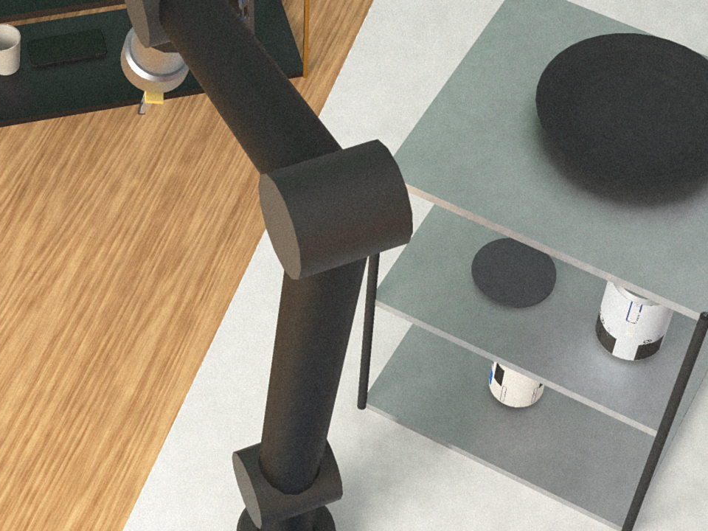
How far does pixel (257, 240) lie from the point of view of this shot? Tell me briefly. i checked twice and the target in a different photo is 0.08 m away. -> Maybe 2.97 m.
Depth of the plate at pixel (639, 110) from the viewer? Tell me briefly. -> The camera is 1.68 m from the plate at pixel (639, 110).
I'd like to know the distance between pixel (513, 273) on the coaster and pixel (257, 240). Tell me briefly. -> Close to 1.21 m.
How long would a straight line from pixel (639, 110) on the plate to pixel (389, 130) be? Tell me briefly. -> Close to 0.61 m.
